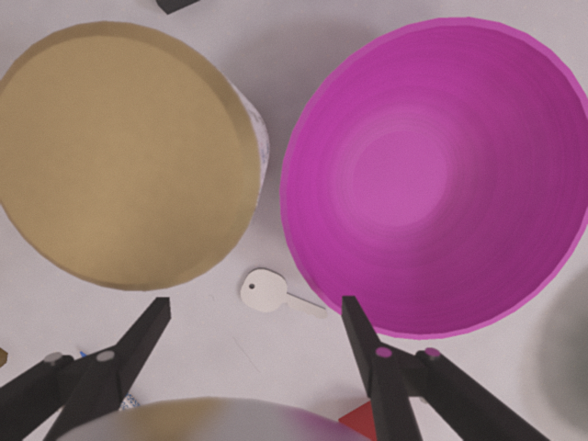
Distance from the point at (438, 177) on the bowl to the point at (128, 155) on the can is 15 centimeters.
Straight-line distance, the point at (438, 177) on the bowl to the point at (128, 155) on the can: 15 centimeters.
